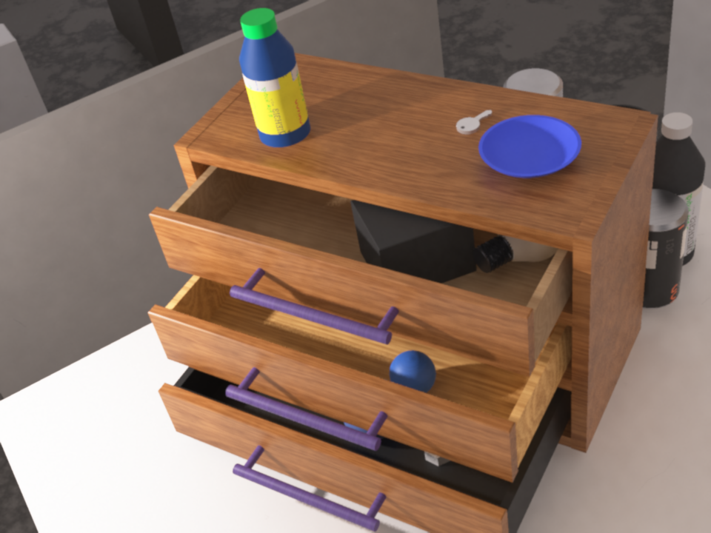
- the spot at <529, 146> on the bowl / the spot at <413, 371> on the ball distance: 22 centimetres
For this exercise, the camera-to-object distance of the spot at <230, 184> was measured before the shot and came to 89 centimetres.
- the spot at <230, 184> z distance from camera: 89 centimetres
